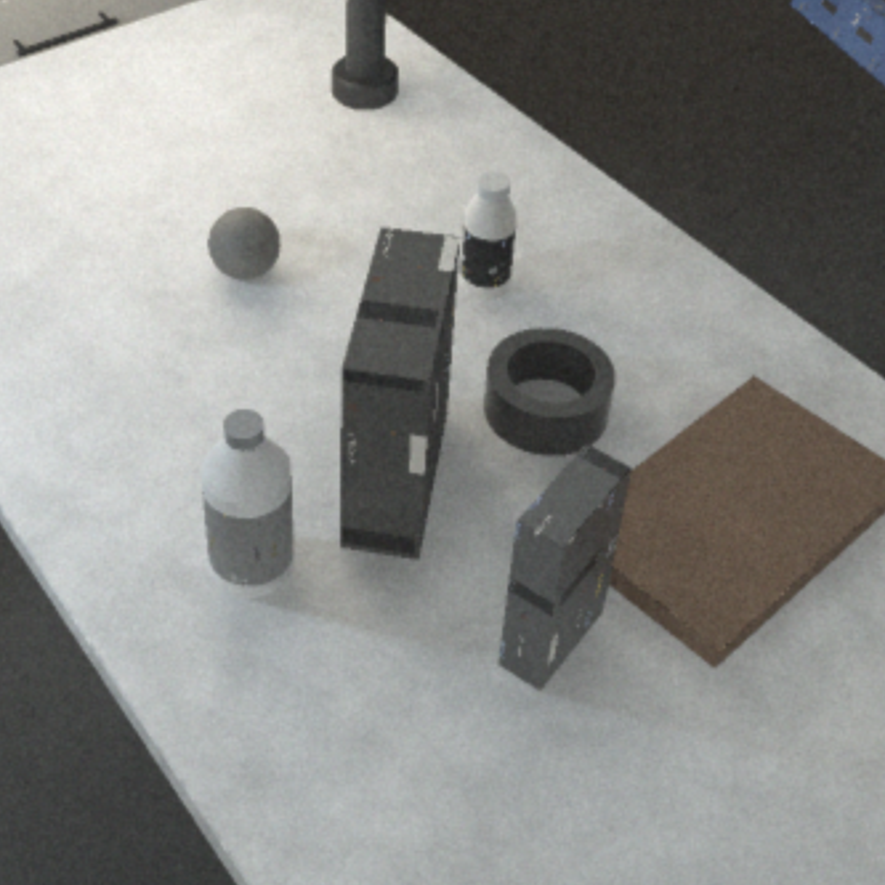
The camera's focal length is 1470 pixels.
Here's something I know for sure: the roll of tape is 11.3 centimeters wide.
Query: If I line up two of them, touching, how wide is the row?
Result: 22.6 centimeters
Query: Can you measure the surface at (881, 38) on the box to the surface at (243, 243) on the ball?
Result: 62.9 centimeters
